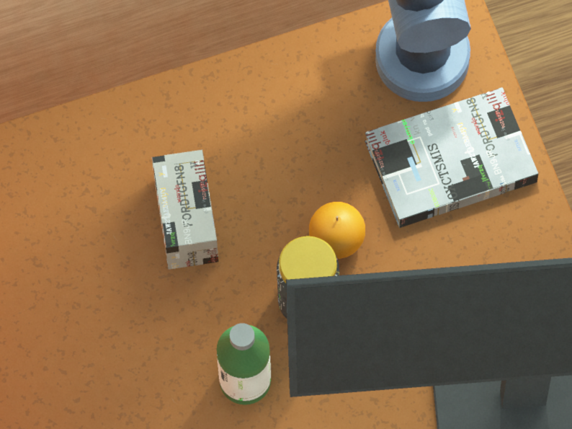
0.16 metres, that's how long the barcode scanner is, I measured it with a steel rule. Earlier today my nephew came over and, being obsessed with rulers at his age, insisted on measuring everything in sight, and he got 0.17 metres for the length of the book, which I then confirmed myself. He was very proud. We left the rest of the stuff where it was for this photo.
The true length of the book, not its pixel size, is 0.17 metres.
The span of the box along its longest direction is 0.13 metres.
